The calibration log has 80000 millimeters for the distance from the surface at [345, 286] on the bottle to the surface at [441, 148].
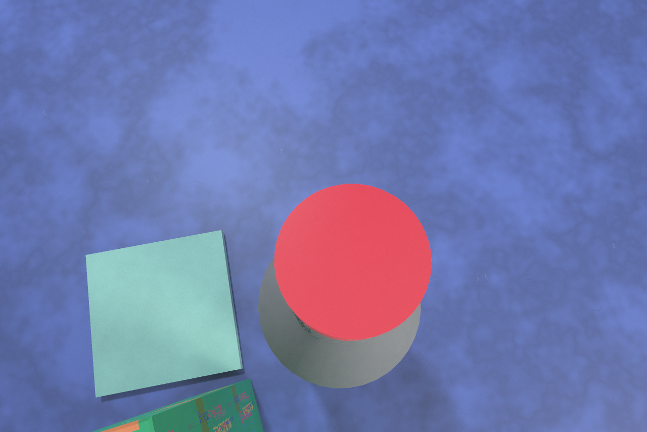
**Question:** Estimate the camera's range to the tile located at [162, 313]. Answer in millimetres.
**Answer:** 314 millimeters

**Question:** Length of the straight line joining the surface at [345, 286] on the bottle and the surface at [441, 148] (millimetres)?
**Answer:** Roughly 273 millimeters. The 80000 millimeters figure must have the wrong number or unit.

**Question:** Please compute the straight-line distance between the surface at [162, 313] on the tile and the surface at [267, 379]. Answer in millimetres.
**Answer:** 77 millimeters

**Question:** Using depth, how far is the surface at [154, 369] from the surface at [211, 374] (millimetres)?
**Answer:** 34 millimeters

